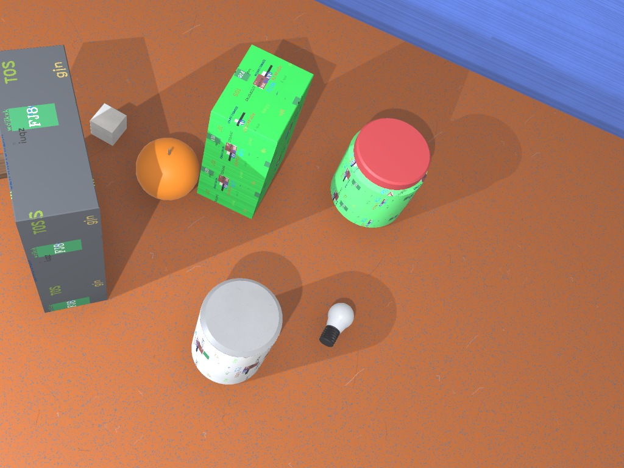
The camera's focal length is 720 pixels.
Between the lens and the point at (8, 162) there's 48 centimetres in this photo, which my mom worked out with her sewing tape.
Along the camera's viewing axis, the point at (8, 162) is 48 centimetres out.
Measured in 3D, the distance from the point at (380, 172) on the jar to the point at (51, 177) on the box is 29.2 centimetres.
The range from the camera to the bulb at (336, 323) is 66 centimetres.
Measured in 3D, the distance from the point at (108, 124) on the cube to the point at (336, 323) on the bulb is 28.6 centimetres.
